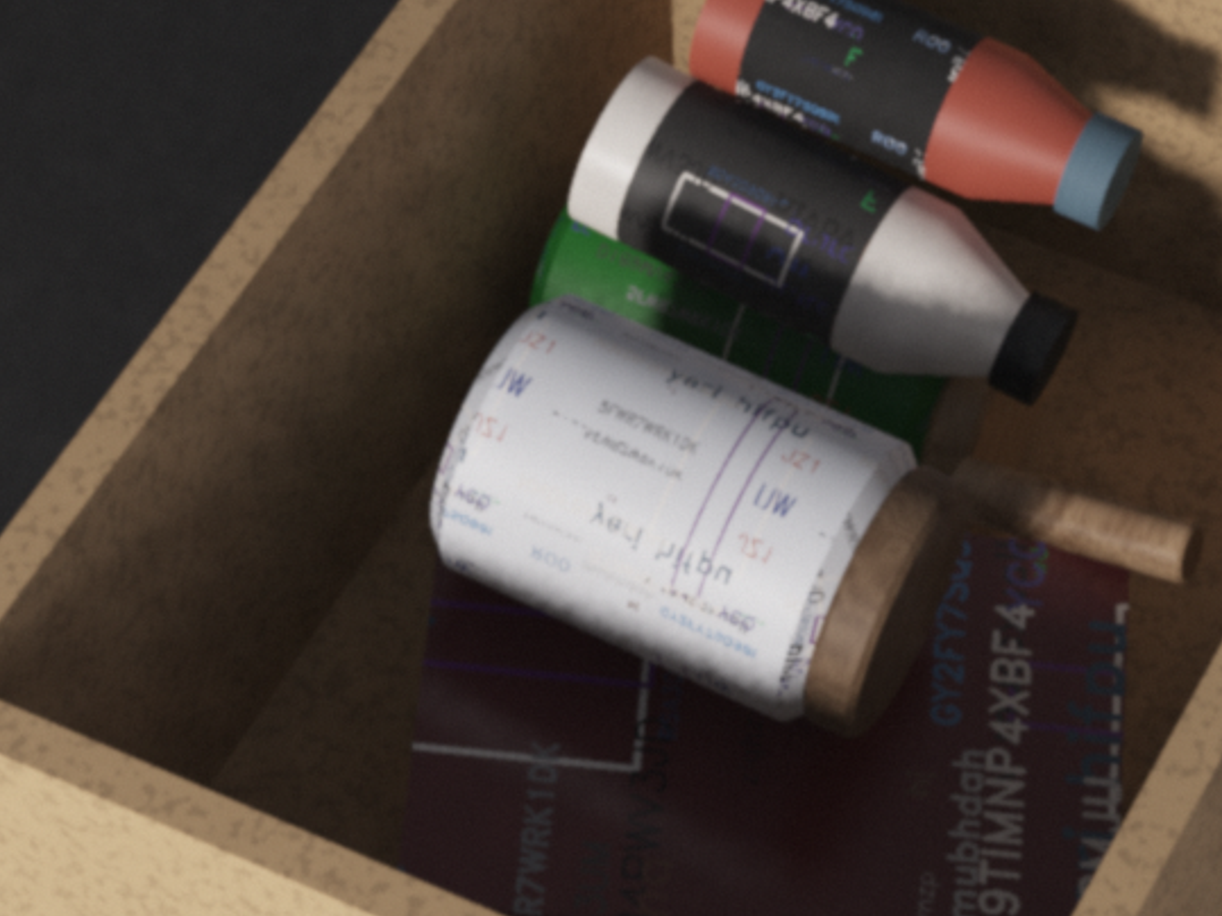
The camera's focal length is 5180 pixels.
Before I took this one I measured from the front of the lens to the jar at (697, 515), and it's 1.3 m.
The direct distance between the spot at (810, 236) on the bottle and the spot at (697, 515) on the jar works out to 0.1 m.
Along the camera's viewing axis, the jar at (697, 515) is 1.3 m out.
